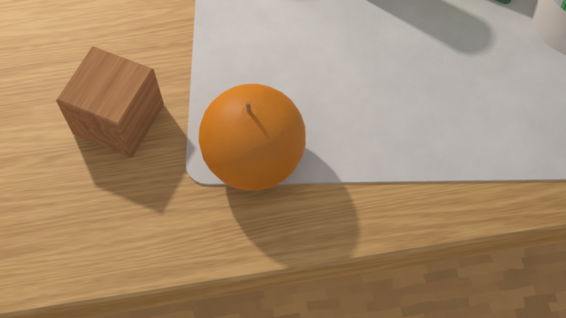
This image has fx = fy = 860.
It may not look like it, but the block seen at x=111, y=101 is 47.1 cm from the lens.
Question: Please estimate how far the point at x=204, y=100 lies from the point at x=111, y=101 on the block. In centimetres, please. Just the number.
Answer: 6.4

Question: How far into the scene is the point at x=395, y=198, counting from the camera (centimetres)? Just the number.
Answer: 48.2

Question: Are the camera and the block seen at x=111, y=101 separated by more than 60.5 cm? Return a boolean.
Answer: false

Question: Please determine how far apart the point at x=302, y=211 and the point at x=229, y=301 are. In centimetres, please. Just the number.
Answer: 58.1

